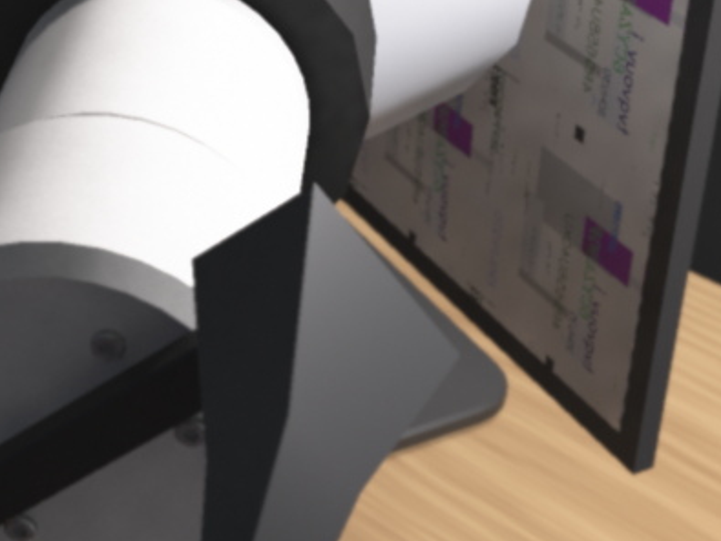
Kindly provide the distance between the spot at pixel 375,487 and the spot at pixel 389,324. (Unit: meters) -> Looks like 0.49m.
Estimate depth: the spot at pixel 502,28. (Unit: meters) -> Maybe 0.41m.
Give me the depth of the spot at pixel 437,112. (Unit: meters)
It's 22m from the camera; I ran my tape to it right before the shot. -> I think there's been a mix-up: it looks like 0.58m, not 22m.
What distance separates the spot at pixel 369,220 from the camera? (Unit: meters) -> 0.65m.
